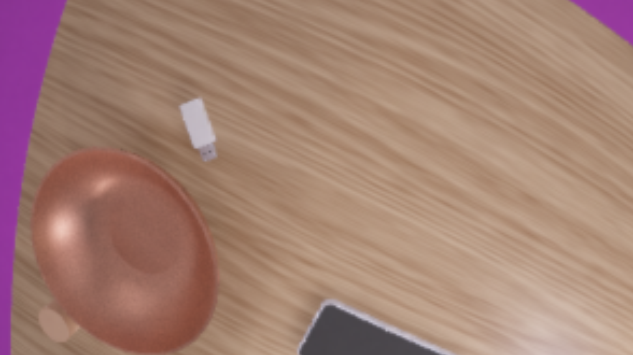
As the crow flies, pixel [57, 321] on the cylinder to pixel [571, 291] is 0.474m.
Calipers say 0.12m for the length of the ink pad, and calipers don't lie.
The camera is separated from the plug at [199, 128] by 0.356m.
